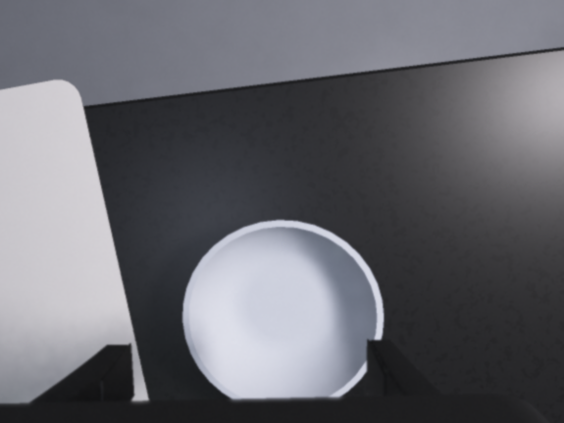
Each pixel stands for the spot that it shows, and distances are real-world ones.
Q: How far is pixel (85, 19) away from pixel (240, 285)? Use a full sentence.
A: The vector from pixel (85, 19) to pixel (240, 285) has a length of 0.809 metres.
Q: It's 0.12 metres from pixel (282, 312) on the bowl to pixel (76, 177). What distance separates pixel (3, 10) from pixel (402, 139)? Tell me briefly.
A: Between pixel (3, 10) and pixel (402, 139), the distance is 0.854 metres.
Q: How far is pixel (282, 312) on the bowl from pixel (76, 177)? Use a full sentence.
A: A straight line from pixel (282, 312) on the bowl to pixel (76, 177) would be 0.12 metres long.
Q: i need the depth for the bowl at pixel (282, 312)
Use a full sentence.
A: The bowl at pixel (282, 312) has a depth from the camera of 0.216 metres.
